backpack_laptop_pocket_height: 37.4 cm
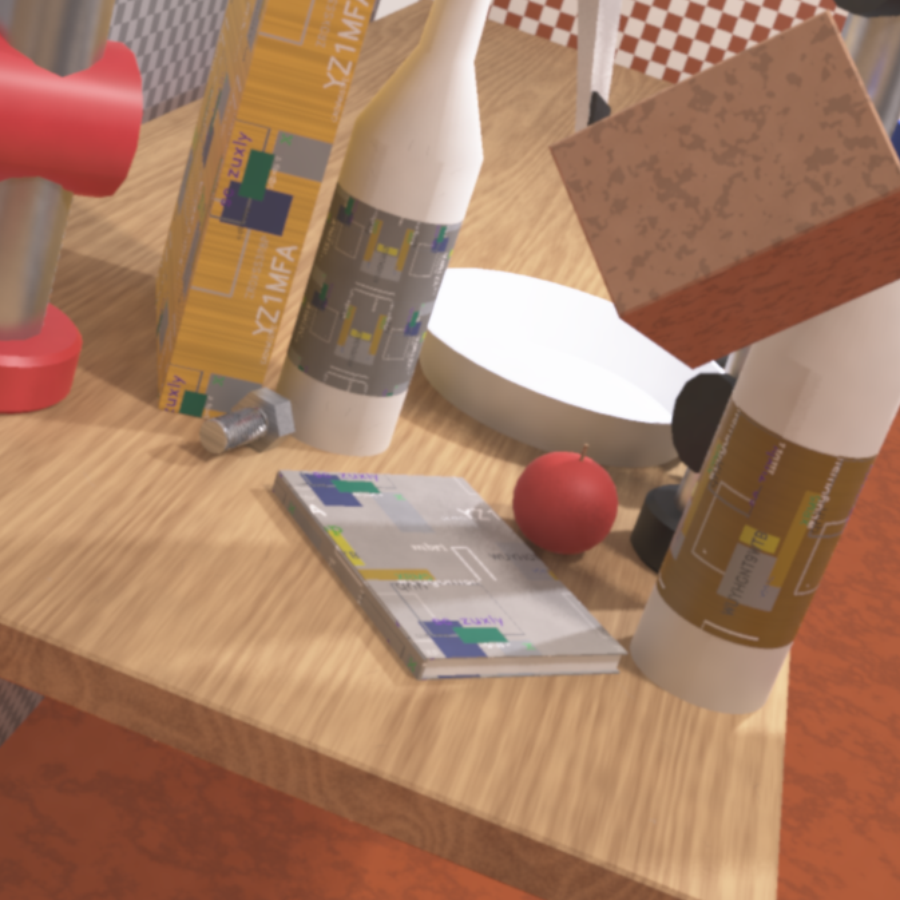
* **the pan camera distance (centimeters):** 127.2
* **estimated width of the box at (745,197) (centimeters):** 7.2
